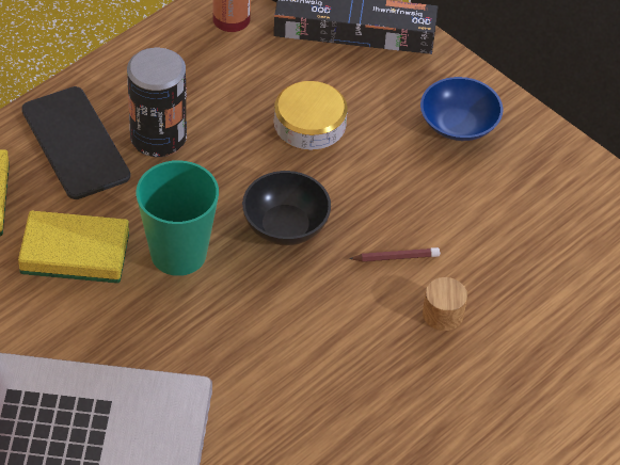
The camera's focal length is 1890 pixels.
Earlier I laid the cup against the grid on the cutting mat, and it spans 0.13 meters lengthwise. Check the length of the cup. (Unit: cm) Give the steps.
Actual size ≈ 13.0 cm (given)
So the length is 13.0 cm.
